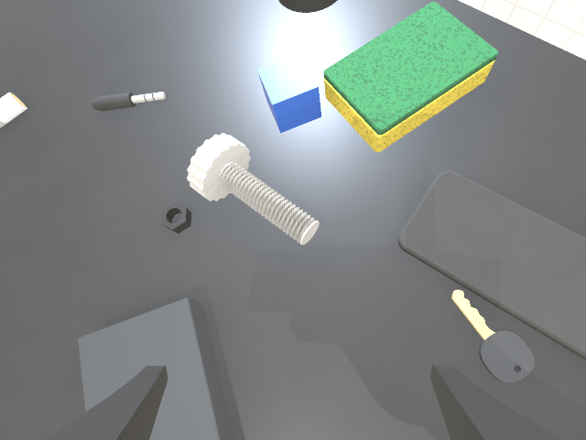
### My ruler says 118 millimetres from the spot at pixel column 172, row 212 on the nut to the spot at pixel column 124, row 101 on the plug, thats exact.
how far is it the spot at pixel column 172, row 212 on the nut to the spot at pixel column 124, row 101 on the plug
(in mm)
118 millimetres.

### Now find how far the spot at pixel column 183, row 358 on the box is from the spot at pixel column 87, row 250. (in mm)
129 millimetres.

